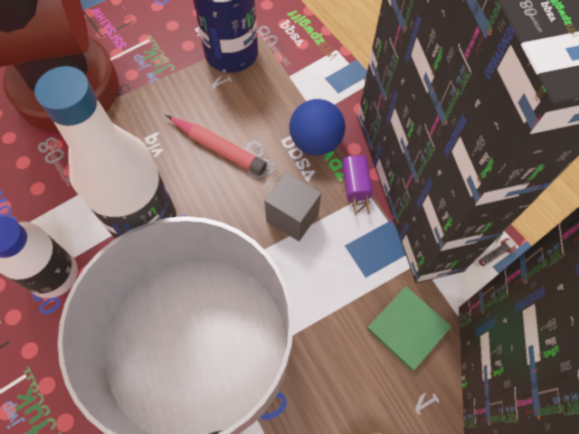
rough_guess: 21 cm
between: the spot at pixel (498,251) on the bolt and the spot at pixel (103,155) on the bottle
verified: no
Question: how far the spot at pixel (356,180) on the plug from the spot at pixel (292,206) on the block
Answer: 7.8 cm

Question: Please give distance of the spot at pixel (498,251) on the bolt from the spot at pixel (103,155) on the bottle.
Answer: 36.2 cm

